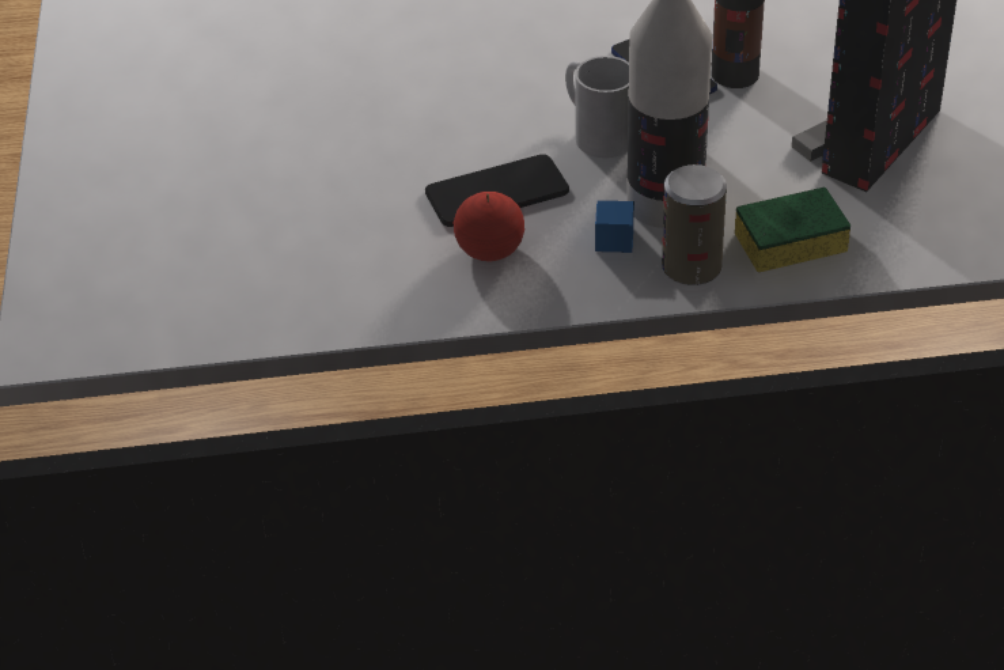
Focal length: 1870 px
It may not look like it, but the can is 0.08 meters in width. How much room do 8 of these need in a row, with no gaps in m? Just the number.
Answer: 0.64
